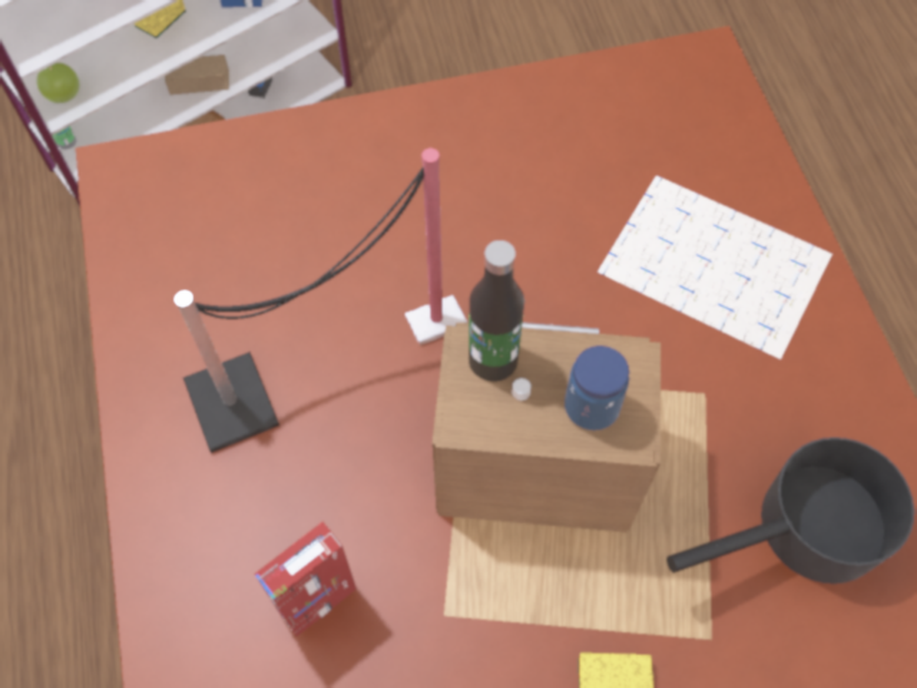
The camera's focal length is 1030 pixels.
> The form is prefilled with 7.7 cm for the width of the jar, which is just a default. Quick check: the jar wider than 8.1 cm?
No
